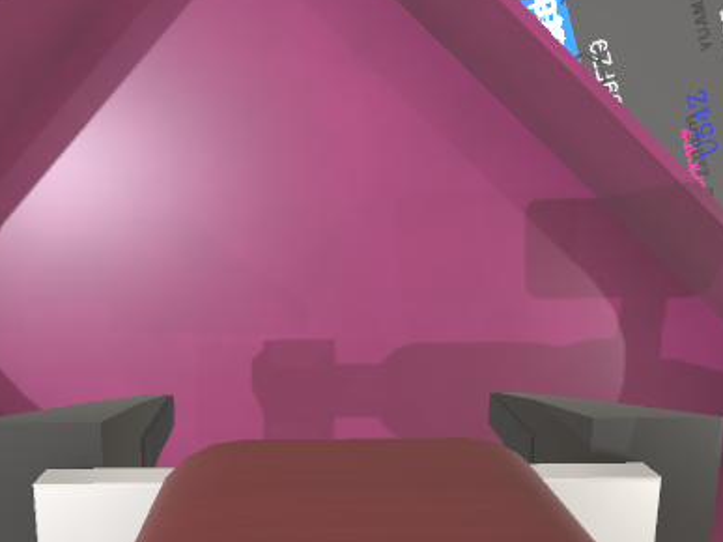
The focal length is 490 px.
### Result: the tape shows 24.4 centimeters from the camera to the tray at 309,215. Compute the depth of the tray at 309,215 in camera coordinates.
24.4 centimeters

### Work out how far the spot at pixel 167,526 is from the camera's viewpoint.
9 centimeters

